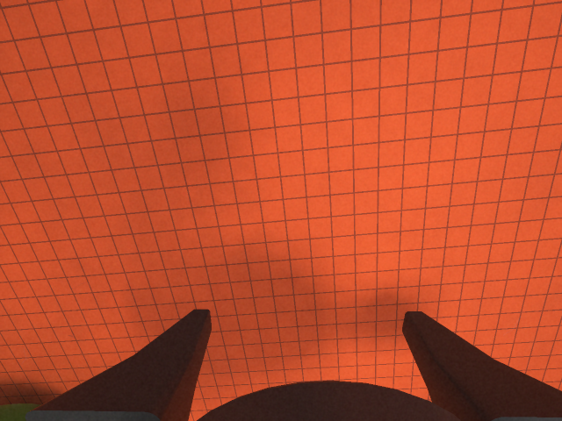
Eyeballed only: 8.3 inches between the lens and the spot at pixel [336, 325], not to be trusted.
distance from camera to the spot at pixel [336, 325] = 5.5 inches
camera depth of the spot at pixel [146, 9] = 3.7 inches
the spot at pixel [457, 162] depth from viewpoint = 4.3 inches
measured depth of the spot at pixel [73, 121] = 4.2 inches
